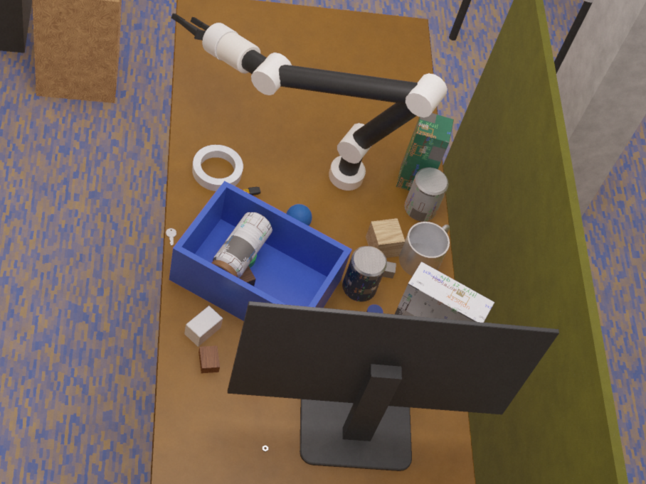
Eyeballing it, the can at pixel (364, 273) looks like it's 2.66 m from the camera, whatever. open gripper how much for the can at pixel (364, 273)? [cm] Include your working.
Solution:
Distance from the camera ≈ 241.3 cm
Edge pixels: (348, 267), (380, 280)
Apparent size = √((380 − 348)² + (280 − 267)²) = 35 px
Focal length ≈ 1190 px
Real size = distance from the camera × apparent size / focal length = 241.3 × 35 / 1190 = 7.1 cm
